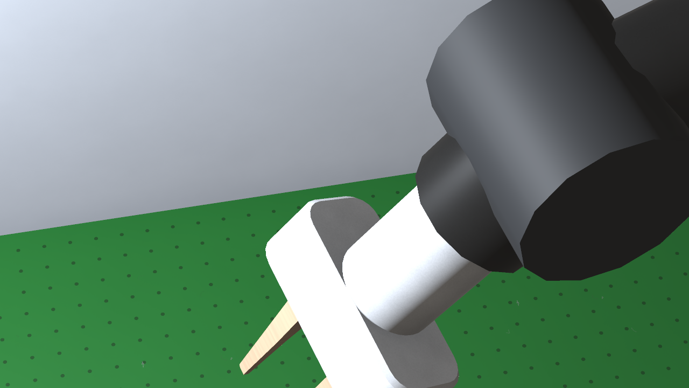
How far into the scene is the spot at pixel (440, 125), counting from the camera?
152.5 centimeters.
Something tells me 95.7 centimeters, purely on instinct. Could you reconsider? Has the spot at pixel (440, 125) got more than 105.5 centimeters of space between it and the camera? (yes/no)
Yes.
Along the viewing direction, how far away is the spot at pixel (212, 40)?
138.8 centimeters.
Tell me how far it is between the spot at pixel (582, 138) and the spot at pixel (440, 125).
68.6 centimeters.
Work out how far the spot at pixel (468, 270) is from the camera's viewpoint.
93.6 centimeters.
